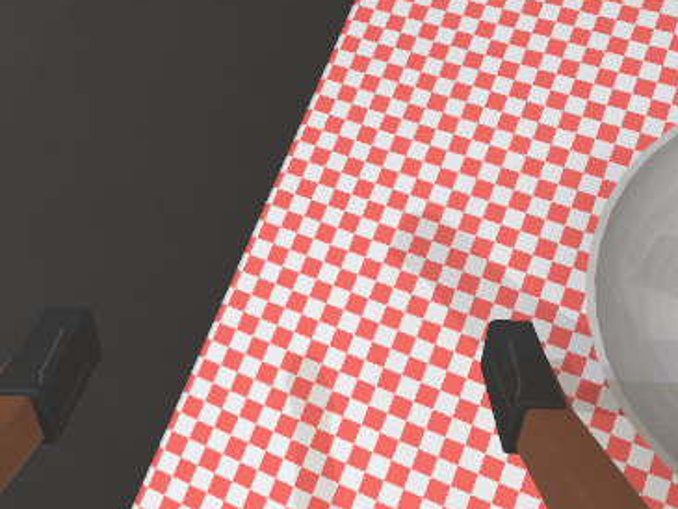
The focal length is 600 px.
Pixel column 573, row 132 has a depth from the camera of 26.2 cm.
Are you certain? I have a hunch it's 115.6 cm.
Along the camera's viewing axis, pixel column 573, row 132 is 26.2 cm out.
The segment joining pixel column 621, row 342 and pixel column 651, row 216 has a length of 5.2 cm.
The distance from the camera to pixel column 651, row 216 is 23.1 cm.
